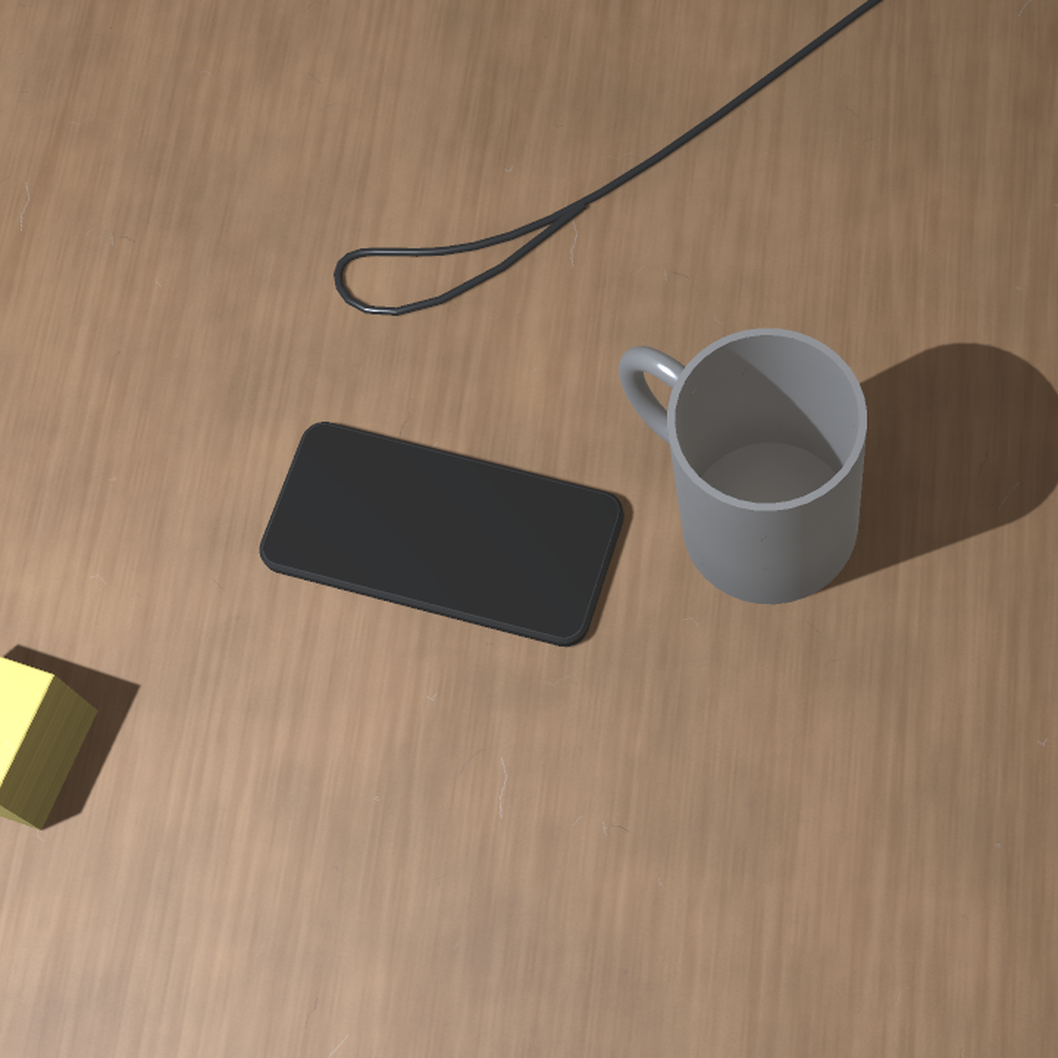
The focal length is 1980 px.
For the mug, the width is 8 centimeters.
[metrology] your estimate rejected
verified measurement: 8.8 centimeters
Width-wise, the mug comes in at 8.8 centimeters.
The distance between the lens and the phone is 91.3 centimeters.
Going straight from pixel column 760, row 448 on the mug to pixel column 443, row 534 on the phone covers 15.3 centimeters.
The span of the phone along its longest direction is 15.8 centimeters.
